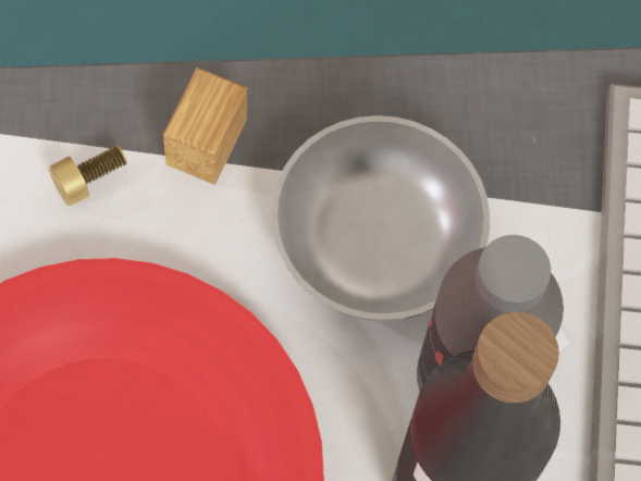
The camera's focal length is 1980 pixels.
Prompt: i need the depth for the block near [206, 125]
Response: ~97 cm

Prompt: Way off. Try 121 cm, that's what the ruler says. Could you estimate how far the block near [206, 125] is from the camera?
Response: 121 cm

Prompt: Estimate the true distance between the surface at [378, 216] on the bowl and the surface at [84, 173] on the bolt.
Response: ~19 cm

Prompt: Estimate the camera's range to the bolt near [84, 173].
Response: ~123 cm

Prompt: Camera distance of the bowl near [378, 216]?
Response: ~124 cm

